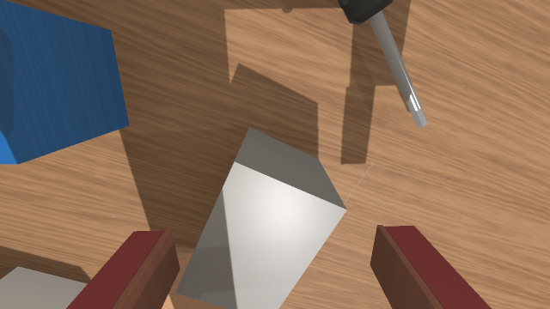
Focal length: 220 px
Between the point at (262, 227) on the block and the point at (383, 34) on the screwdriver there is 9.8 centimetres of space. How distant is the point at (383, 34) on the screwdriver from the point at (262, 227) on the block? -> No need to estimate: it's 9.8 centimetres.
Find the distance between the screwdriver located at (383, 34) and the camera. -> 9.7 centimetres from the camera.
